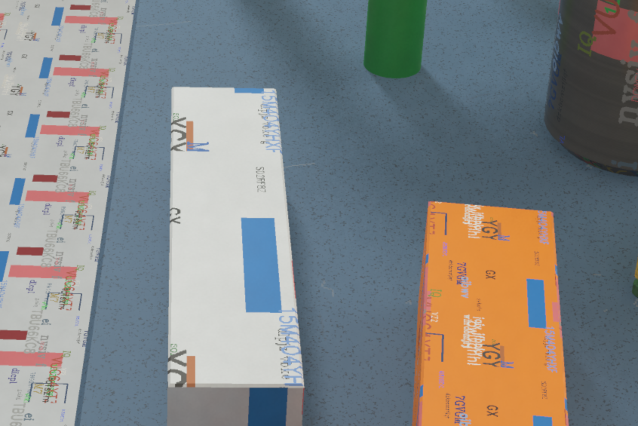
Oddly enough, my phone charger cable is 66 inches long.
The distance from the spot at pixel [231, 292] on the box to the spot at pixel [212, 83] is 8 inches.
